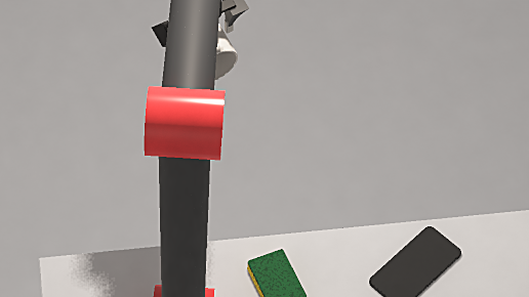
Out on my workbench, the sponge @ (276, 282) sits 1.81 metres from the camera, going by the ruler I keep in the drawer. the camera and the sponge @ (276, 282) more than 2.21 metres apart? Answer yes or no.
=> no
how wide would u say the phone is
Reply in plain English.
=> 0.06 metres
